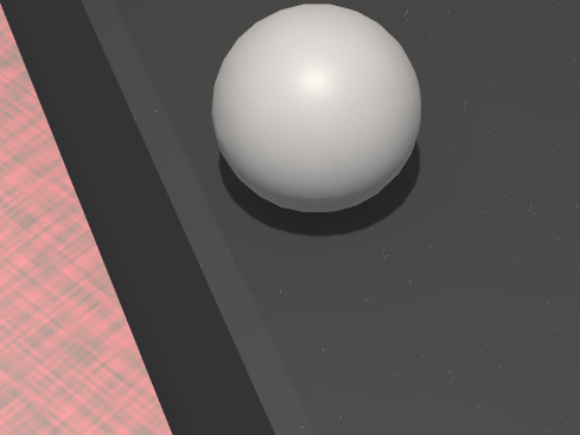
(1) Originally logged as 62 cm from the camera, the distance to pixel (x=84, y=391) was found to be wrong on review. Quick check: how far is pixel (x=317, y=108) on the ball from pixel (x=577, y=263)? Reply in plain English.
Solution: Measured in 3D, the distance from pixel (x=317, y=108) on the ball to pixel (x=577, y=263) is 10.1 cm.
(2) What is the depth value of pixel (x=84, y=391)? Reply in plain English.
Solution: The z-distance from the camera to pixel (x=84, y=391) is 53.8 cm.
